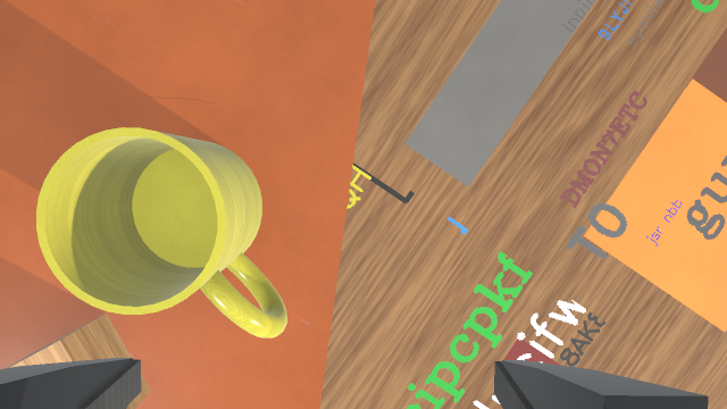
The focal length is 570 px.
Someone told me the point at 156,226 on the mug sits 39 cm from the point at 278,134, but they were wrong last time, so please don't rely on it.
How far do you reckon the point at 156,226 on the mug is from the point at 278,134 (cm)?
7.6 cm
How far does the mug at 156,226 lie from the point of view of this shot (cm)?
28.2 cm
